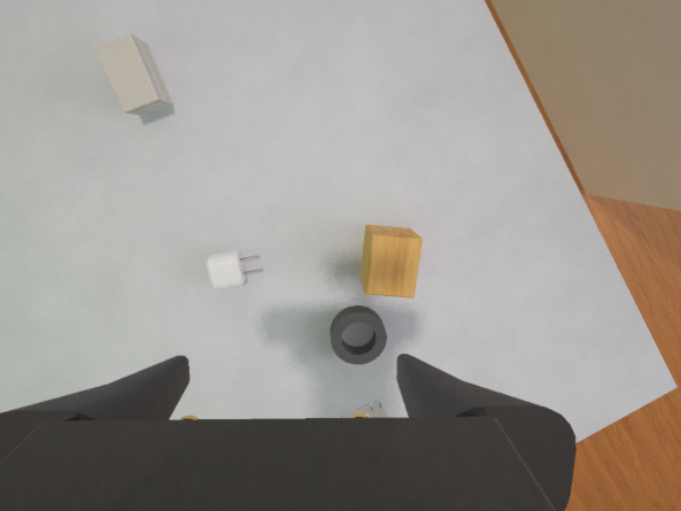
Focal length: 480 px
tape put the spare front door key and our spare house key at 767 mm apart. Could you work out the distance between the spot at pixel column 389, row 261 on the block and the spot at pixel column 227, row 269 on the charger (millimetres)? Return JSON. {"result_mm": 140}
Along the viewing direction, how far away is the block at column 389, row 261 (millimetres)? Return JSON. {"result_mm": 391}
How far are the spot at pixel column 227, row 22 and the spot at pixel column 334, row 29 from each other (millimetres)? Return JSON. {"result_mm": 87}
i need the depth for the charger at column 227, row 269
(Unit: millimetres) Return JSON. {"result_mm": 417}
